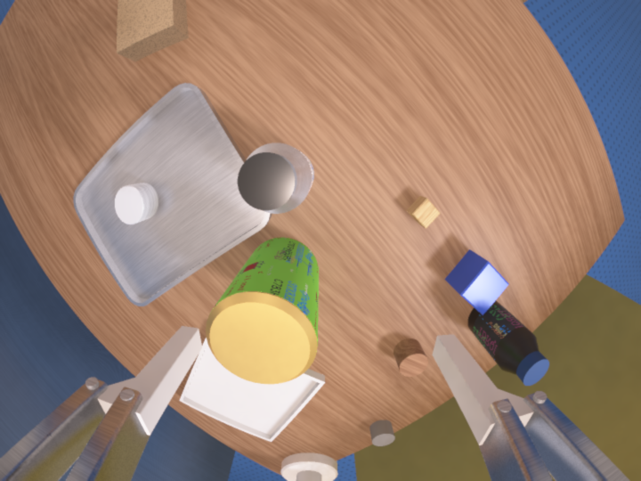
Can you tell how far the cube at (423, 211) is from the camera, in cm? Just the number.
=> 23.2
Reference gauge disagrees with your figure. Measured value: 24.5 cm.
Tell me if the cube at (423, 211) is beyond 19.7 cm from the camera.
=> yes
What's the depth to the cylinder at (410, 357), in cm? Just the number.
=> 27.5
